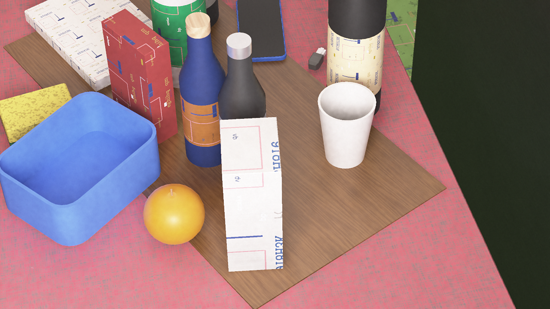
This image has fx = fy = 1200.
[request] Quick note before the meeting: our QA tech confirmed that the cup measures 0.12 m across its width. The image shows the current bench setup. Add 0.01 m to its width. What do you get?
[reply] 0.13 m
